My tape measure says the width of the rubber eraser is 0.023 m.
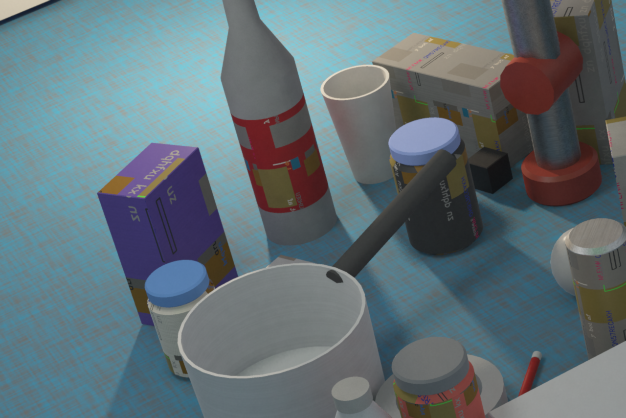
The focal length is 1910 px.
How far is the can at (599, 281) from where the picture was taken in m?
1.59

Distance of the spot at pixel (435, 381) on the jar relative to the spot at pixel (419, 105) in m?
0.6

